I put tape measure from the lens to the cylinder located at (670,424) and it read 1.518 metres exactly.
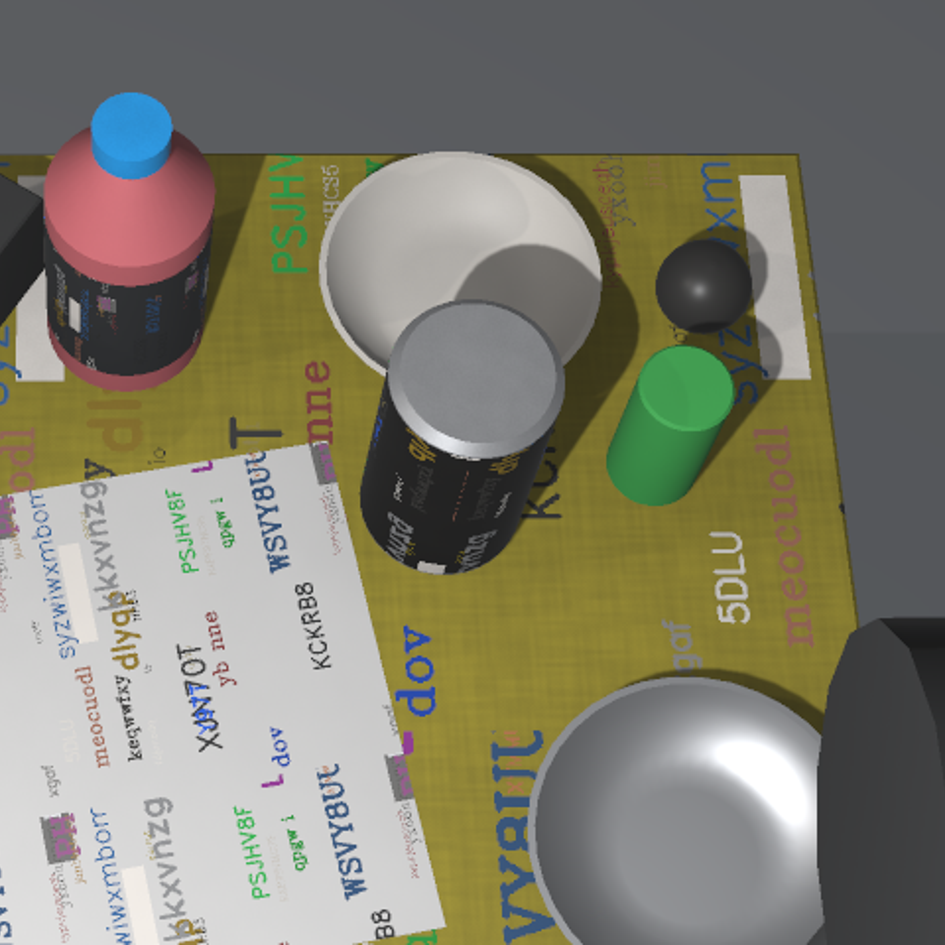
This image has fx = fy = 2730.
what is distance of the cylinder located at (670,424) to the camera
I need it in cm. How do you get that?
Distance from the camera: about 151.8 cm (given)
Answer: 151.8 cm
